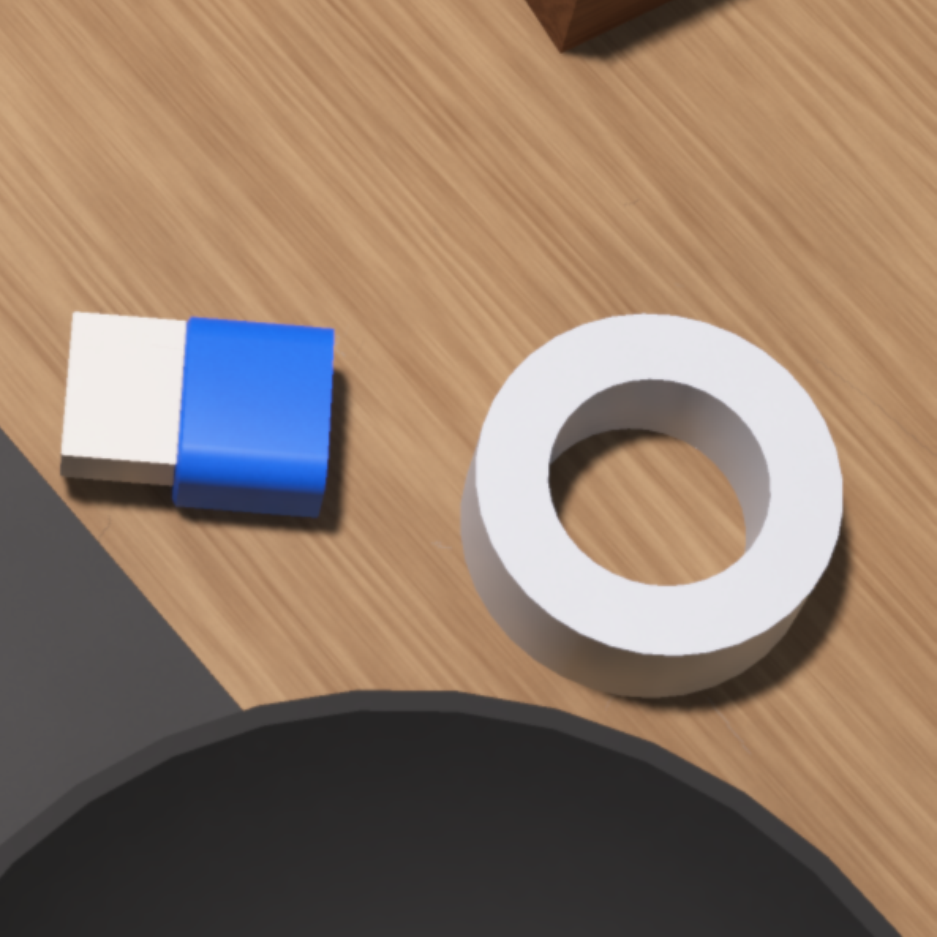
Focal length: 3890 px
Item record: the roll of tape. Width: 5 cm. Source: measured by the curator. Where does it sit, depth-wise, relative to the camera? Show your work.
True size ≈ 5.0 cm (given)
Endpoints: (480, 438), (820, 574)
Size in pixels = √((820 − 480)² + (574 − 438)²) = 366 px
Depth = focal length × true size ÷ size in pixels = 3890 × 5.0 ÷ 366 = 53.1 cm
